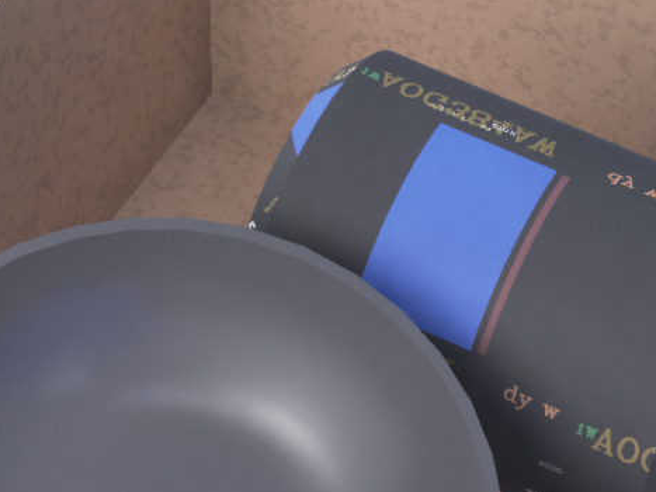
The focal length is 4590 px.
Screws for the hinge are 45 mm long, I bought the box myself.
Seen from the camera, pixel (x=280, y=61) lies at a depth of 1266 mm.
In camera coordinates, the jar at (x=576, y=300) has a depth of 1039 mm.
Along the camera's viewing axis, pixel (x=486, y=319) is 1044 mm out.
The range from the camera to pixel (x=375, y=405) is 1040 mm.
